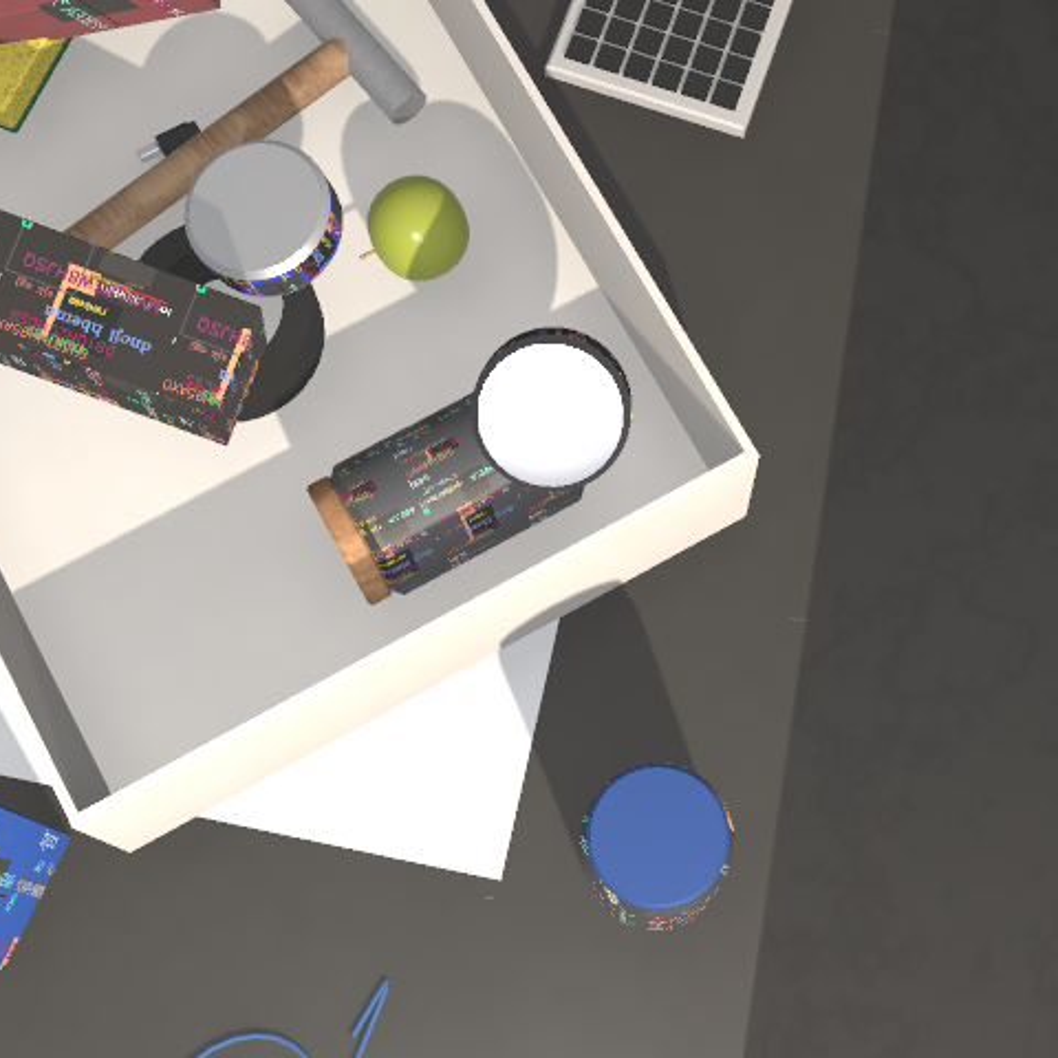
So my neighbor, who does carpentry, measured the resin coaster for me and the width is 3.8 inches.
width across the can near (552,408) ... 3.3 inches
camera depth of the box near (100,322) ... 40.6 inches
